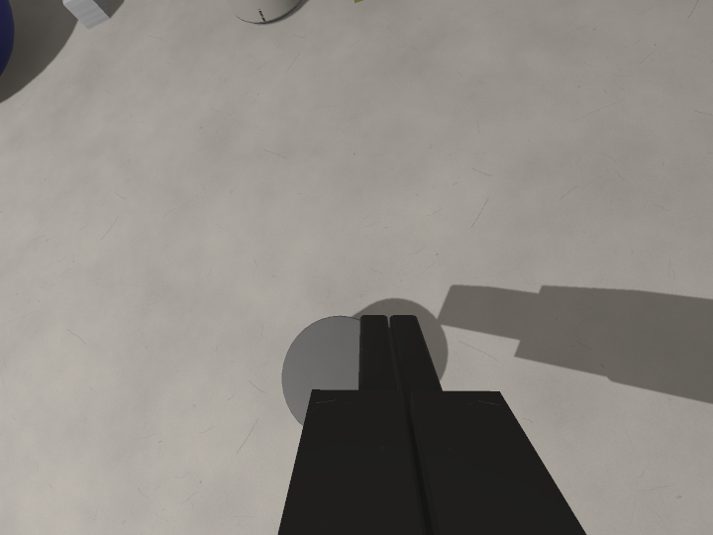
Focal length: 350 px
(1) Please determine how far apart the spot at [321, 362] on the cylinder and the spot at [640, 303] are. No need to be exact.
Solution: It's about 15 cm.
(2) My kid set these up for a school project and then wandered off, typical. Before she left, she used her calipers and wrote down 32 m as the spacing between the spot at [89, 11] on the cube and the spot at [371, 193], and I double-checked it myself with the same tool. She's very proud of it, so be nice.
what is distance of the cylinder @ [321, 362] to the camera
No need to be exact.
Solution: 16 cm, roughly.
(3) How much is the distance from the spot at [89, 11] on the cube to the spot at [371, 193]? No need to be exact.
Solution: That 32 m doesn't fit this picture. I'd estimate 32 cm.
